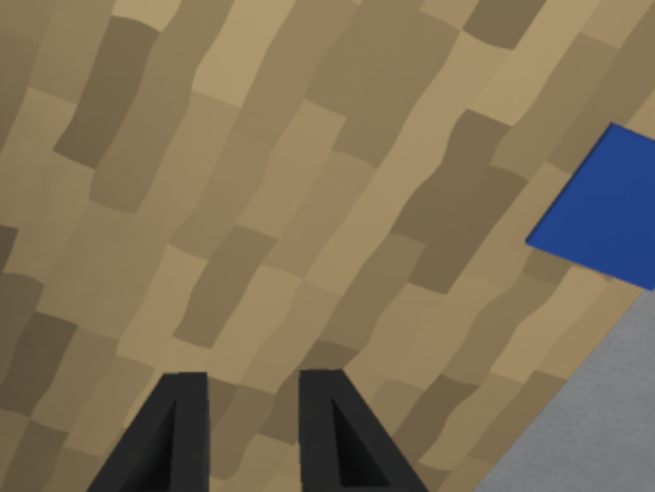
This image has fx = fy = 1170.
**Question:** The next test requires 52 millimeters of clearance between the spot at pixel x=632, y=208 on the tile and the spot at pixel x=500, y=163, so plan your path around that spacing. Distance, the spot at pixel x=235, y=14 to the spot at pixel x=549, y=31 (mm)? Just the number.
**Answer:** 122

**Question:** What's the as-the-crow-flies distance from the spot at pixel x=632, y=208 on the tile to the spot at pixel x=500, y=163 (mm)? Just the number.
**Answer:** 62

